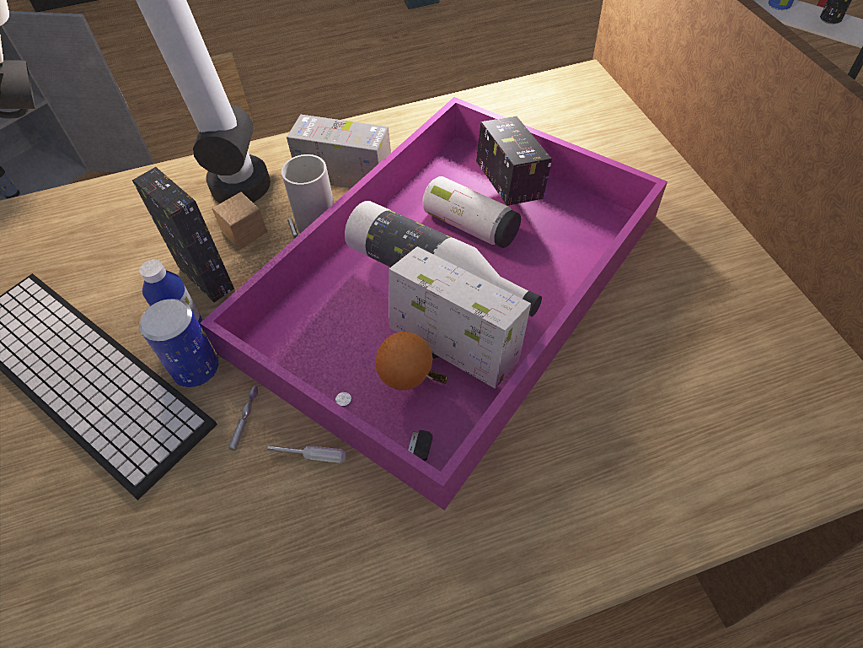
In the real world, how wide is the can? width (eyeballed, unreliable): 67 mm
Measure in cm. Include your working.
Distance from the camera ≈ 83.5 cm
Endpoints: (158, 357), (202, 328)
Span in pixels = √((202 − 158)² + (357 − 328)²) = 53 px
Focal length ≈ 650 px
Physical span = distance from the camera × span in pixels / focal length = 83.5 × 53 / 650 = 6.8 cm
